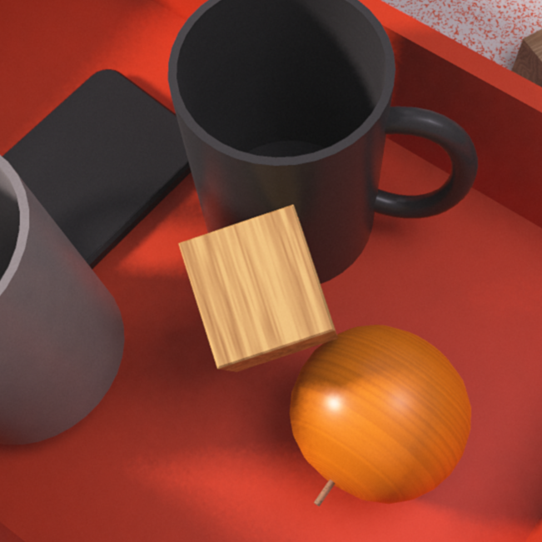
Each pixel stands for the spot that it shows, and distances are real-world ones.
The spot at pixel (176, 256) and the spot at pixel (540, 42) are 19.6 centimeters apart.
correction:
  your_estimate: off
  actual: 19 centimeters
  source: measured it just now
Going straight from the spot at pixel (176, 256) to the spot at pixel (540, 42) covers 19 centimeters.
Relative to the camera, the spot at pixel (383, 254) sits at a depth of 35.8 centimeters.
